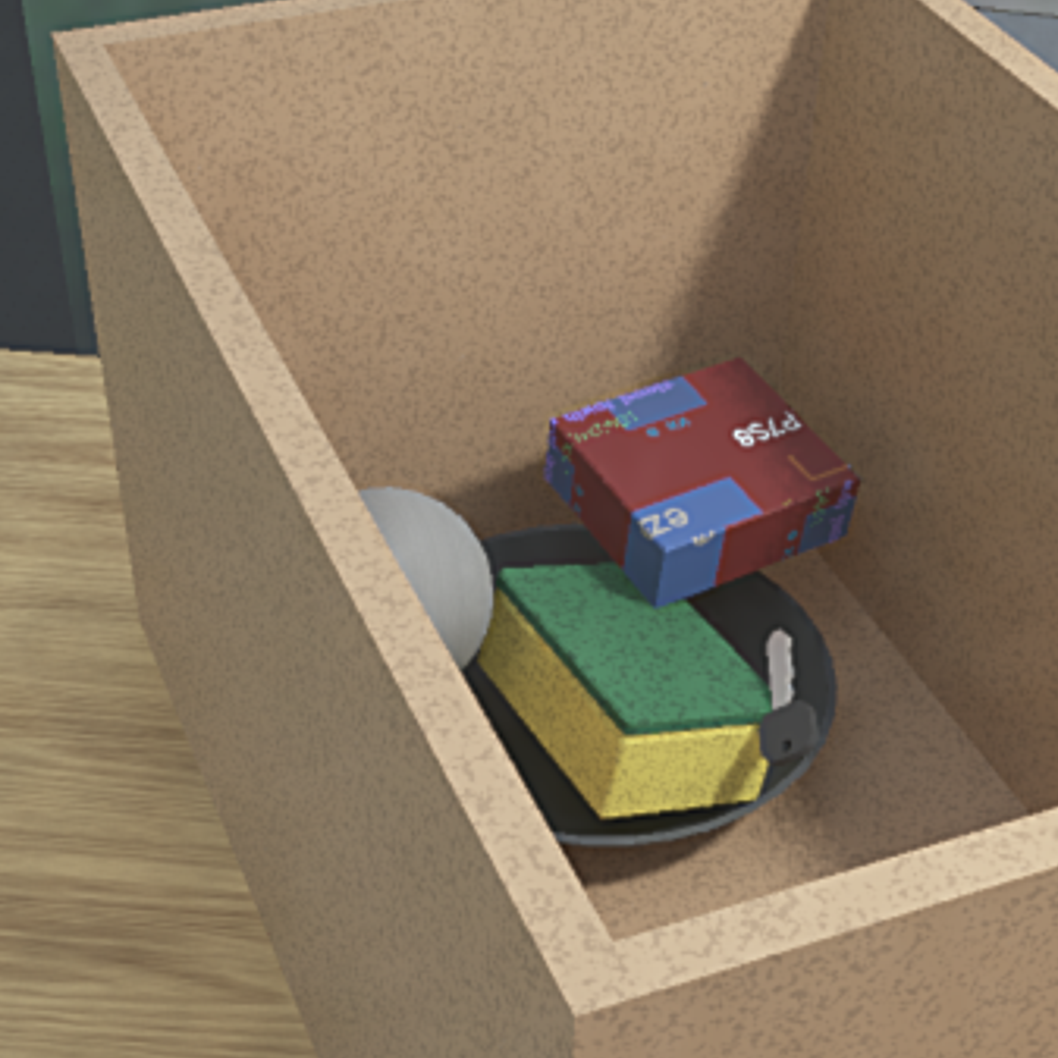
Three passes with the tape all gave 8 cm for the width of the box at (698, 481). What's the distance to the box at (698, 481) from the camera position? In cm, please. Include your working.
True span = 8.0 cm (as stated)
Opposite edges: (585, 521), (814, 435)
Span in pixels = sqrt((814 - 585)^2 + (521 - 435)^2) = 245 px
Focal length ≈ 1990 px
Depth = focal length * true span / span in pixels = 1990 * 8.0 / 245 = 65.0 cm
